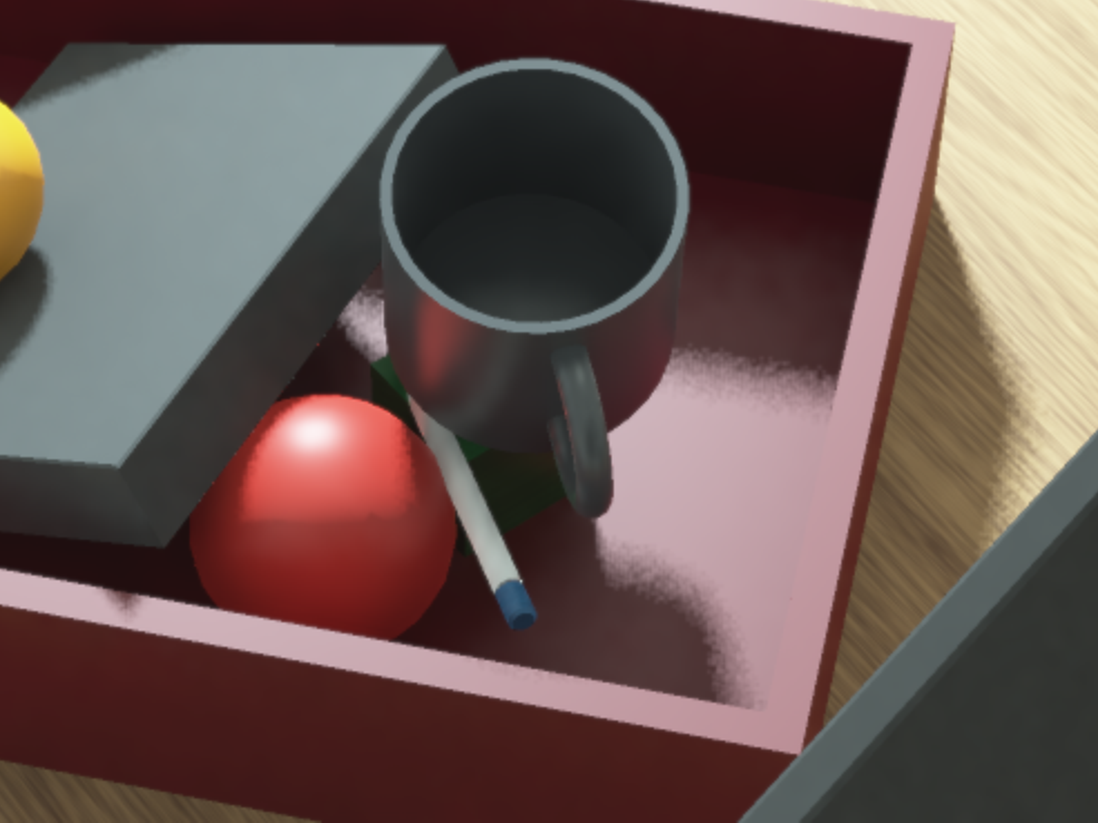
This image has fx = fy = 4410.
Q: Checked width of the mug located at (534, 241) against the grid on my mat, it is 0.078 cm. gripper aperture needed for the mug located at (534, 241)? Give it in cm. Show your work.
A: 0.078 cm can't be right, so I'll go by the picture.
Depth ≈ 116.6 cm
Edge pixels: (383, 270), (676, 300)
Size in the image = sqrt((676 - 383)^2 + (300 - 270)^2) = 295 px
Real size = depth * size in the image / focal length = 116.6 * 295 / 4410 = 7.8 cm
